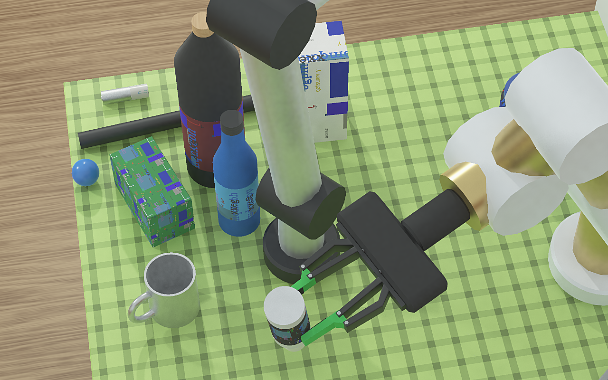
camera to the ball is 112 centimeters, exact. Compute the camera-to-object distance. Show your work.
Depth ≈ 112.0 cm (from the question)
There's nothing to calculate: the depth is 112.0 cm.
